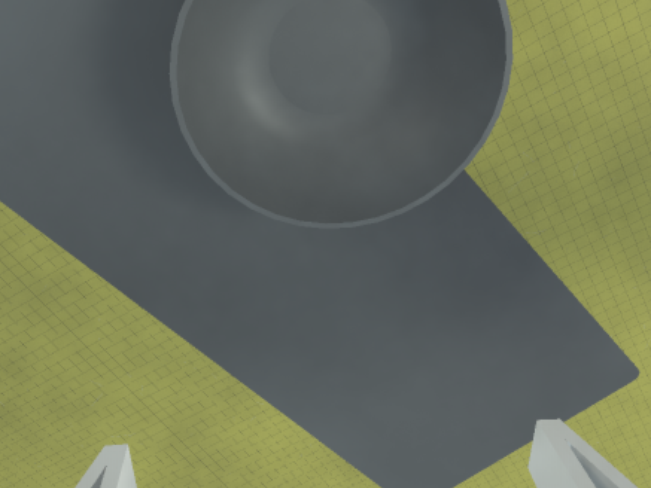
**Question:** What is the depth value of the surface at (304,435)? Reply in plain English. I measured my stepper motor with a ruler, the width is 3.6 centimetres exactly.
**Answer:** It's 46.7 centimetres away.

